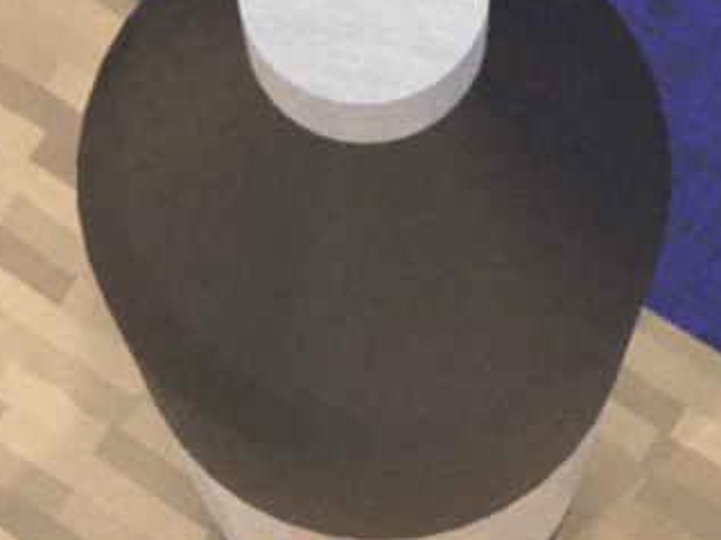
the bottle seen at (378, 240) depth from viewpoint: 34.1 cm
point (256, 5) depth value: 31 cm
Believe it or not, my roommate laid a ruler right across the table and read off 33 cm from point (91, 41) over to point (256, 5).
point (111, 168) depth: 37.1 cm
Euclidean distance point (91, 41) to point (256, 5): 33 cm
